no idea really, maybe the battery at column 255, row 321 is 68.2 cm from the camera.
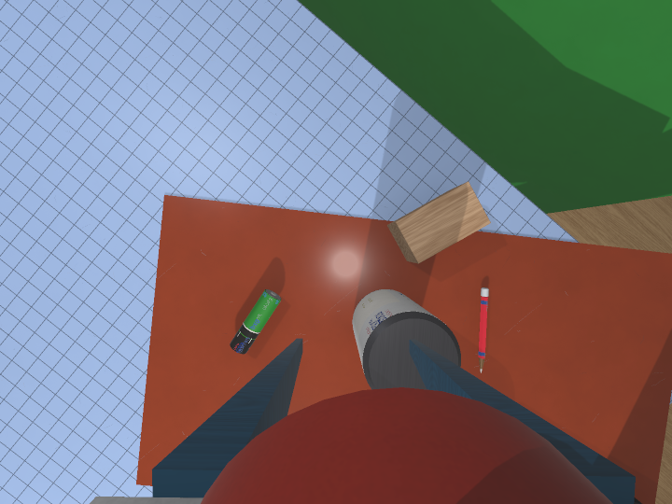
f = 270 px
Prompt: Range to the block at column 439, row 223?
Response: 26.3 cm

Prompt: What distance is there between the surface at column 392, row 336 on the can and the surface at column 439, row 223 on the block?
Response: 12.5 cm

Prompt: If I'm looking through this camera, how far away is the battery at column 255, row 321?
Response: 28.6 cm

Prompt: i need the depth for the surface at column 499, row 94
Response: 58.9 cm

